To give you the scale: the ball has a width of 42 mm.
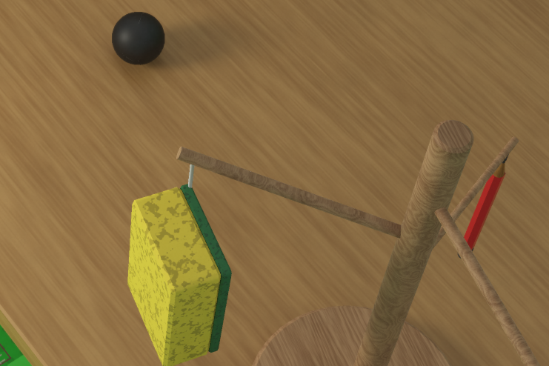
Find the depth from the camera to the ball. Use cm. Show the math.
Actual size ≈ 4.2 cm (given)
Edges: (112, 38), (164, 38)
Apparent size = 164 − 112 = 52 px
Focal length ≈ 1460 px
Depth = focal length × actual size / apparent size = 1460 × 4.2 / 52 = 117.9 cm
